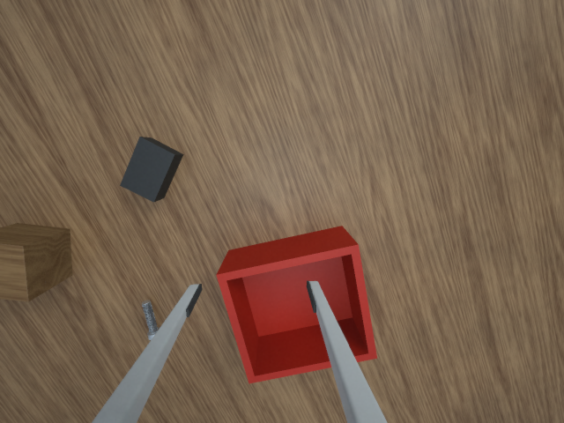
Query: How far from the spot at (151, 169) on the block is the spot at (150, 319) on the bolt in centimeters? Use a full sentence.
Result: Going straight from the spot at (150, 319) on the bolt to the spot at (151, 169) on the block covers 14.8 centimetres.
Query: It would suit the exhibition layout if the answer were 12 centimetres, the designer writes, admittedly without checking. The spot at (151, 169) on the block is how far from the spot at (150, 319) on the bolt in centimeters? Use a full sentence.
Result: The spot at (150, 319) on the bolt and the spot at (151, 169) on the block are 14.8 centimetres apart.
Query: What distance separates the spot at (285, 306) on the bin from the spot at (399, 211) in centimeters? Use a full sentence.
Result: A string stretched from the spot at (285, 306) on the bin to the spot at (399, 211) would measure 14.3 centimetres.
